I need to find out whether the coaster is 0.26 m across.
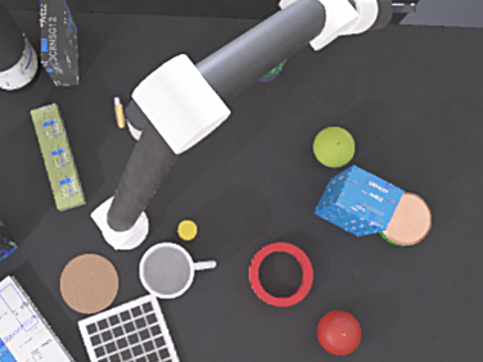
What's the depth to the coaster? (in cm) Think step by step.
True size ≈ 9.2 cm
Opposite edges: (61, 283), (117, 283)
Size in pixels = 117 - 61 = 56 px
Focal length ≈ 840 px
Depth = focal length × true size / size in pixels = 840 × 9.2 / 56 = 138.0 cm
